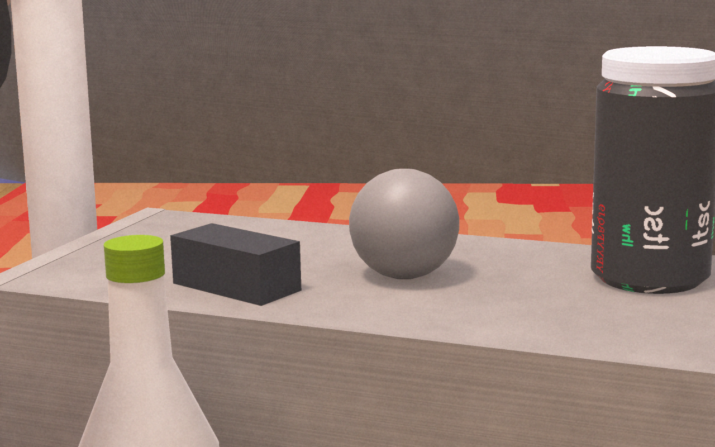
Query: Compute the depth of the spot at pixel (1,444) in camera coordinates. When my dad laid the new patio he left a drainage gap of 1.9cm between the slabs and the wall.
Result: About 75.6cm
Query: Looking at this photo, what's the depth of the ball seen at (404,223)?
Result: About 69.5cm
